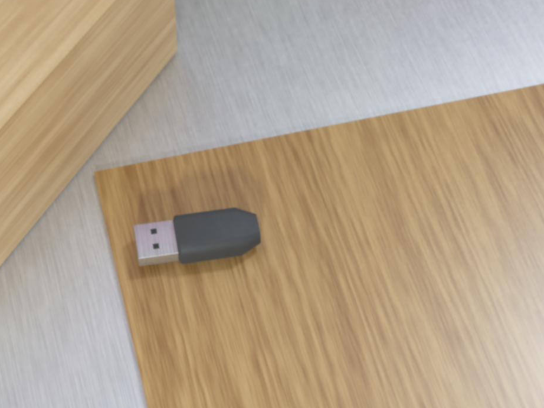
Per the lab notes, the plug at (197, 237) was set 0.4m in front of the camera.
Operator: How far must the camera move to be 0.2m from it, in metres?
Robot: It works out to 0.2m.
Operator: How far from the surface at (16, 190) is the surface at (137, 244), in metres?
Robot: 0.04m
